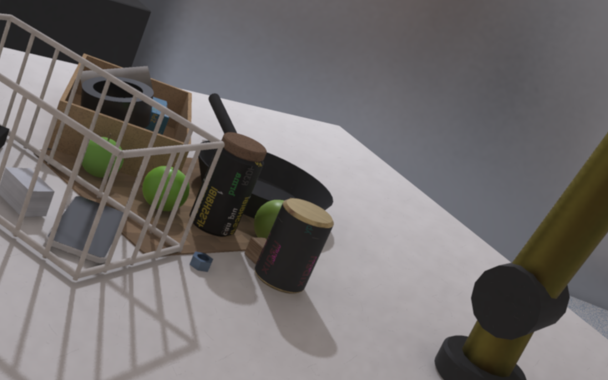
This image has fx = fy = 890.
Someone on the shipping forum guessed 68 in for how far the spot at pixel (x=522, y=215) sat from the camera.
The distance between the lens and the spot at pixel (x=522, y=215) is 165 in.
